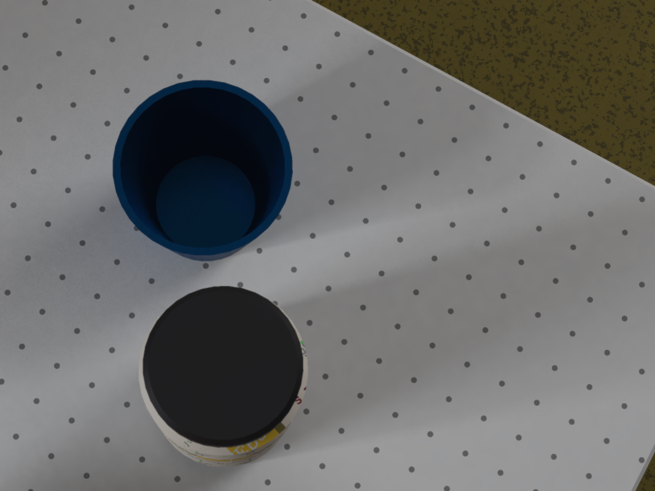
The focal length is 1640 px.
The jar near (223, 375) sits 56.2 centimetres from the camera.
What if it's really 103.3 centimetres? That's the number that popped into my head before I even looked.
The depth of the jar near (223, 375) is 56.2 centimetres.
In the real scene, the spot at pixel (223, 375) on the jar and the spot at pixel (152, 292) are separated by 15 centimetres, point to point.
